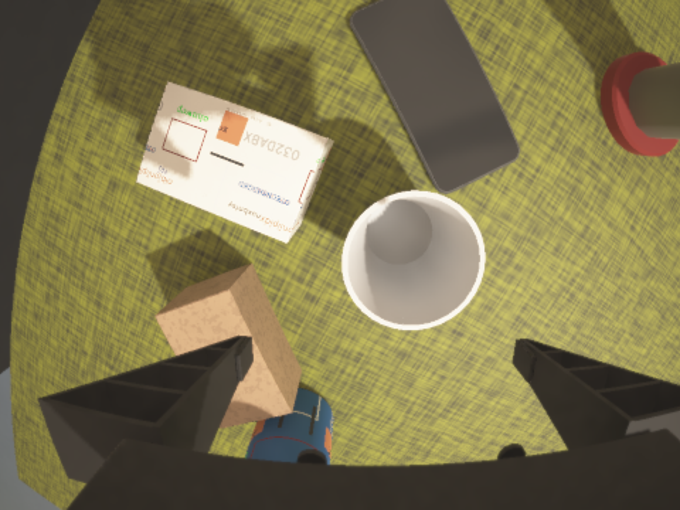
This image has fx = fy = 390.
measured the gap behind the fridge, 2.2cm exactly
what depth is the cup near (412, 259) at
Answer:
Roughly 29.2cm from the viewpoint.
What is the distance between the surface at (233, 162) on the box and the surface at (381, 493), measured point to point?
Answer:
Approximately 20.8cm.
